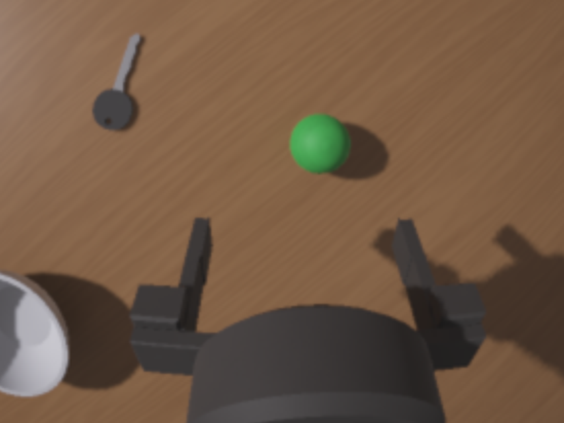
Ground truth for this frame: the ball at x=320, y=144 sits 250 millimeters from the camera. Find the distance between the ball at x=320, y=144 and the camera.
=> 250 millimeters
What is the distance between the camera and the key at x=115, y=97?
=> 256 millimeters
